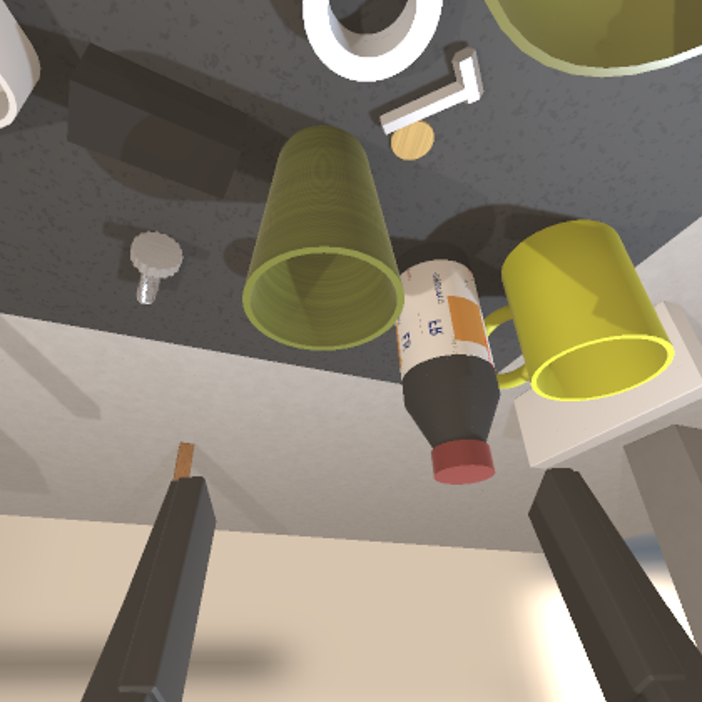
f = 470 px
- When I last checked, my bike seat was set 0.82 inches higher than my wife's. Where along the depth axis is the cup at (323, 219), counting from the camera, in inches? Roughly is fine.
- About 7 inches.
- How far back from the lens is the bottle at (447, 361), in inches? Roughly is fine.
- It's 10 inches away.
